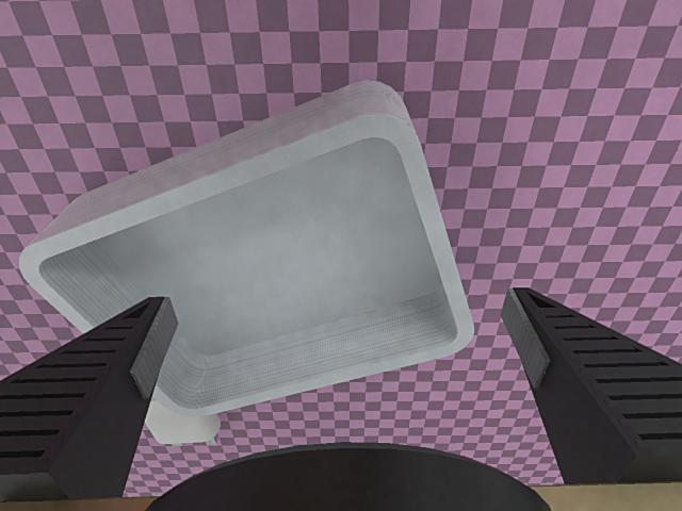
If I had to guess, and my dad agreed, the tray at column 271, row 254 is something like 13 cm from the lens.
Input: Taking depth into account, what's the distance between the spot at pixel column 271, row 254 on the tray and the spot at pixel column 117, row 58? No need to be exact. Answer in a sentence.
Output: The vector from the spot at pixel column 271, row 254 on the tray to the spot at pixel column 117, row 58 has a length of 9 cm.
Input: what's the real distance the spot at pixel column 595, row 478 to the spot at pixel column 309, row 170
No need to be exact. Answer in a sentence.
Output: Going straight from the spot at pixel column 595, row 478 to the spot at pixel column 309, row 170 covers 13 cm.
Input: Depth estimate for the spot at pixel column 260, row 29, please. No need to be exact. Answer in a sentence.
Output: In camera coordinates, the spot at pixel column 260, row 29 has a depth of 14 cm.
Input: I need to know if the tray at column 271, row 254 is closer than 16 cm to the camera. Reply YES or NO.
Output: NO
